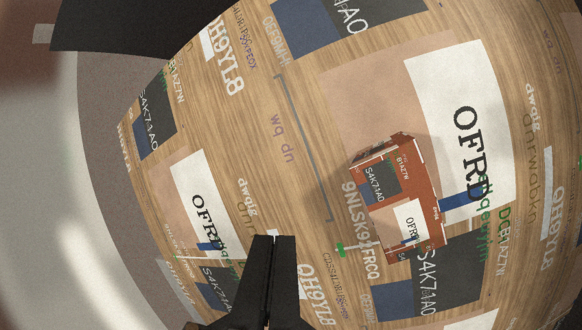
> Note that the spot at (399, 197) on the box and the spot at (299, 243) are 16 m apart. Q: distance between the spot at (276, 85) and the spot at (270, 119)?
3.8 cm
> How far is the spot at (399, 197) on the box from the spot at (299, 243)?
Roughly 15.9 cm. The 16 m figure must have the wrong number or unit.
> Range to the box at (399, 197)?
12.1 cm
